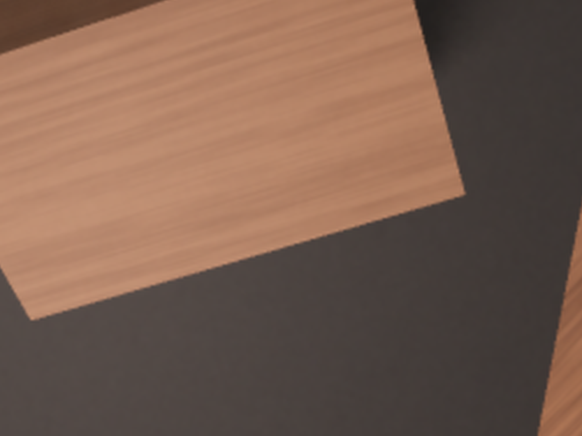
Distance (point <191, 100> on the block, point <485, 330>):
132 millimetres
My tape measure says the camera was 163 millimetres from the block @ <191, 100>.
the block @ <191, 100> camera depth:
163 millimetres
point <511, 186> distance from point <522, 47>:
39 millimetres
